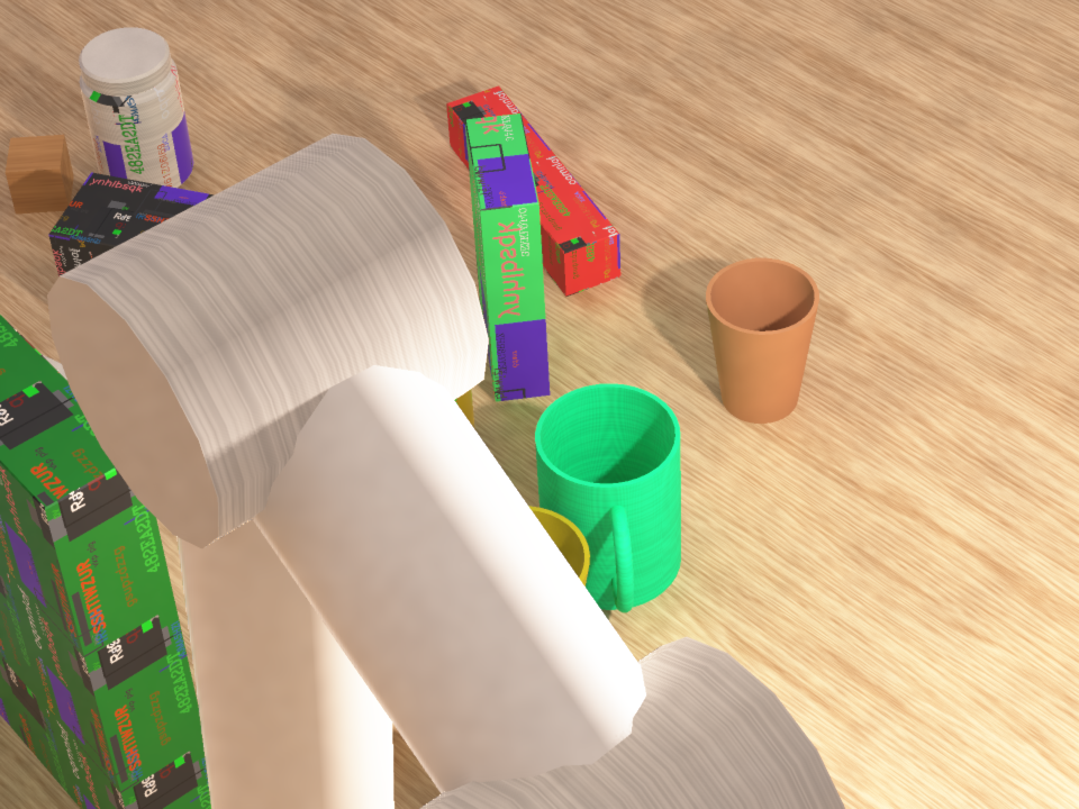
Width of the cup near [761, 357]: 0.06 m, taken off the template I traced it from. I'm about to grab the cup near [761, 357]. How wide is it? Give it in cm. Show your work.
Real span = 6.0 cm (from the question)
So the width is 6.0 cm.
